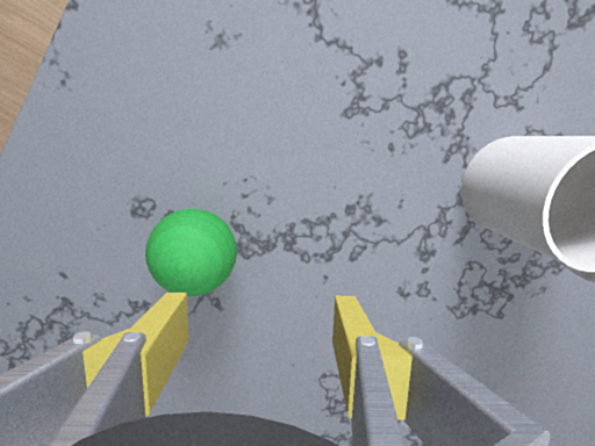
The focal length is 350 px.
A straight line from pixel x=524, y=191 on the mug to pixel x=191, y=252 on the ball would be 220 millimetres long.
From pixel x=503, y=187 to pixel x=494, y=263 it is 103 millimetres.
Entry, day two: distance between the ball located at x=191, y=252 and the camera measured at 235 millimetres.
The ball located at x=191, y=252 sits 235 millimetres from the camera.
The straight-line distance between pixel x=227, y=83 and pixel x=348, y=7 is 107 millimetres.
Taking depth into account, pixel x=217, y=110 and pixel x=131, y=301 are 183 millimetres apart.
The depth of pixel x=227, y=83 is 270 millimetres.
